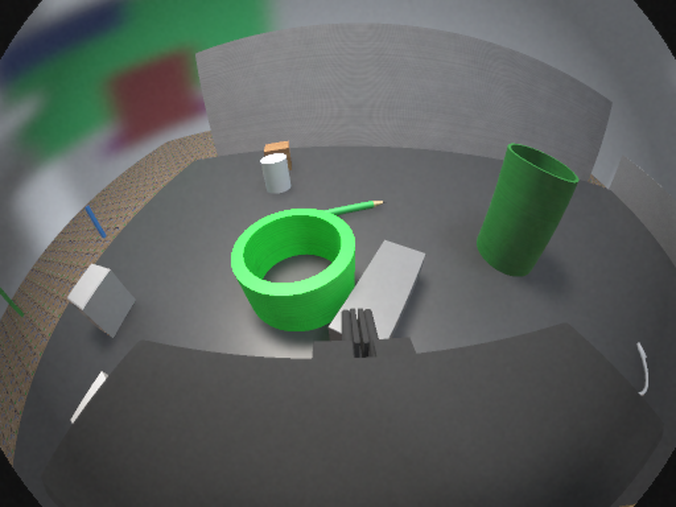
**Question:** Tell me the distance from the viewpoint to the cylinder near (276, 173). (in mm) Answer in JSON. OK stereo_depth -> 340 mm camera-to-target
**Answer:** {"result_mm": 340}

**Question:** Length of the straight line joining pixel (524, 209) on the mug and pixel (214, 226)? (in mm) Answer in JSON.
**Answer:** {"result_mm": 373}

